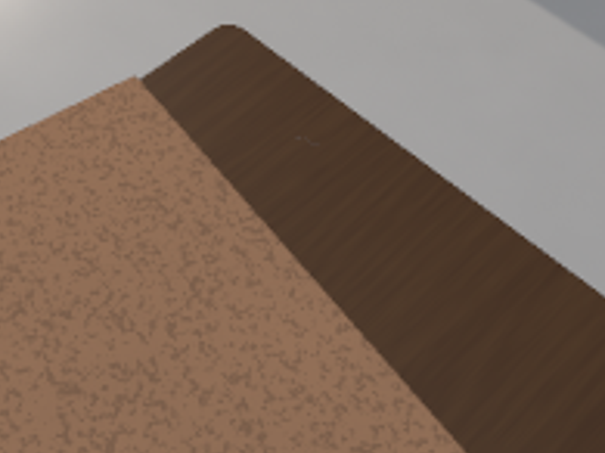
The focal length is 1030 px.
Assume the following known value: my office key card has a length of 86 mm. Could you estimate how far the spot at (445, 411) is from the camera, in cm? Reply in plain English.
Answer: The spot at (445, 411) sits 33.3 centimetres from the camera.
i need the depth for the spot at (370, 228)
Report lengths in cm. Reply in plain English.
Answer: Relative to the camera, the spot at (370, 228) sits at a depth of 36.5 centimetres.
